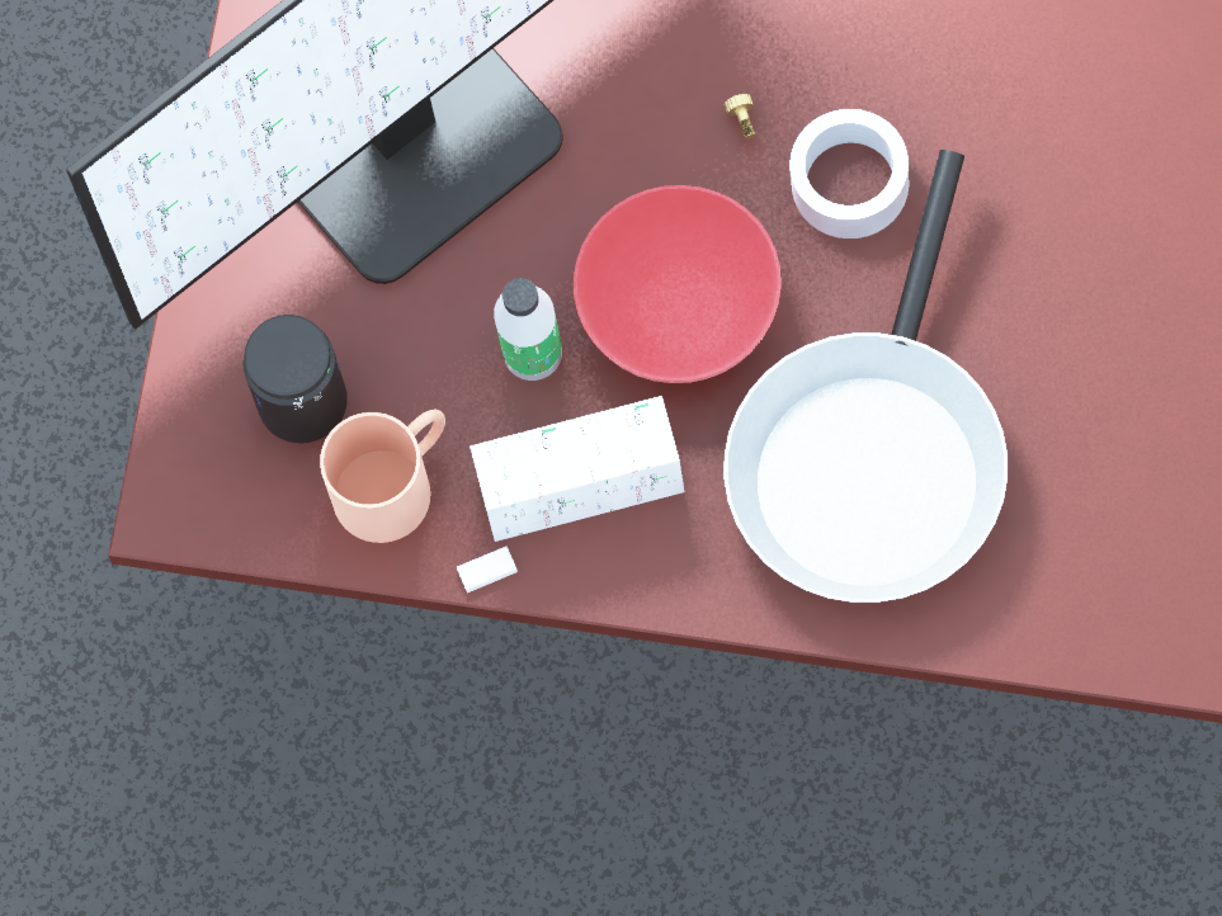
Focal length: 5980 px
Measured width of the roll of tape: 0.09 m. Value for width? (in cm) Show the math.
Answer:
True size ≈ 9.0 cm (your figure)
So the width is 9.0 cm.
